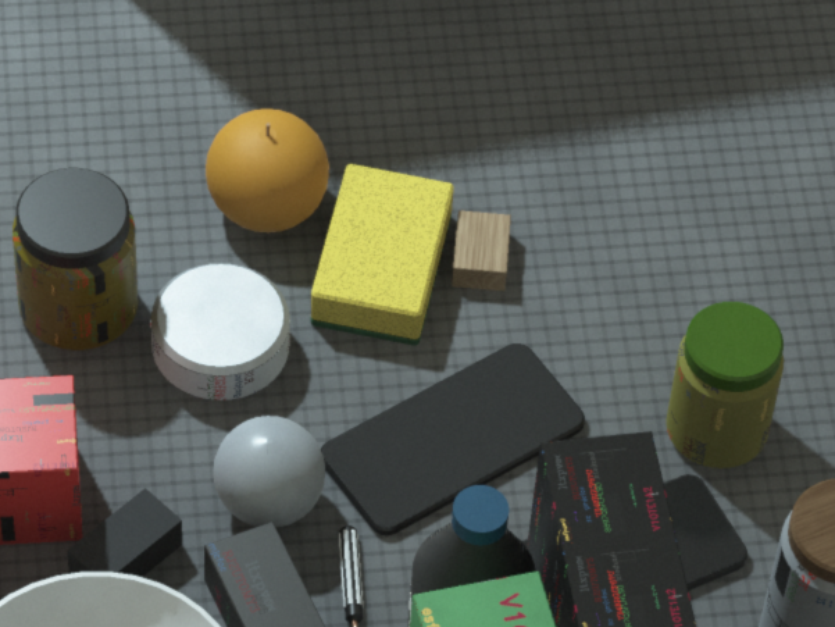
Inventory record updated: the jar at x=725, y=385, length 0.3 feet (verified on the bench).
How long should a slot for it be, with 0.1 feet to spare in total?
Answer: 0.4 feet
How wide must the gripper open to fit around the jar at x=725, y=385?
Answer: approx. 0.2 feet
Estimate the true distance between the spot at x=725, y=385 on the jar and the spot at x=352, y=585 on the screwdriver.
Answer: approx. 0.7 feet
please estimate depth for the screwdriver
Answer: approx. 6 feet
